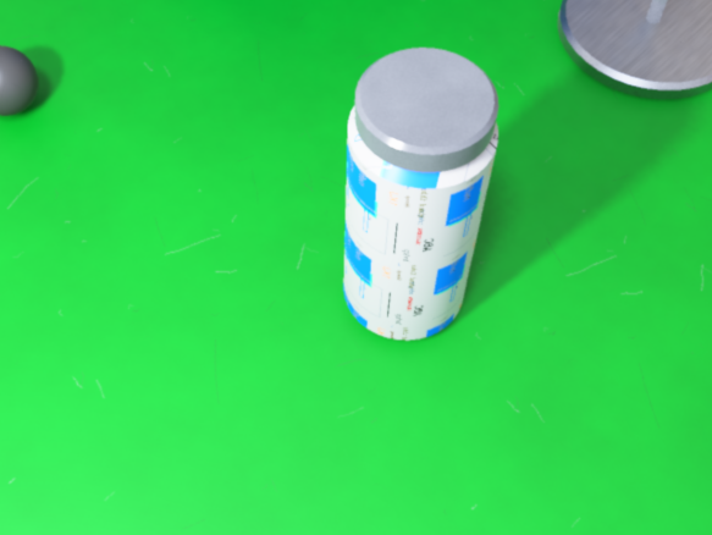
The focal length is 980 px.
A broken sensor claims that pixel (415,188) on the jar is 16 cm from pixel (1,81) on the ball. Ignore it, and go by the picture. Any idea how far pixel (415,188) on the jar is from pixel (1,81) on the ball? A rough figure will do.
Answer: The distance is about 28 cm.
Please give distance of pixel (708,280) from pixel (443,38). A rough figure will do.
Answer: Looks like 22 cm.
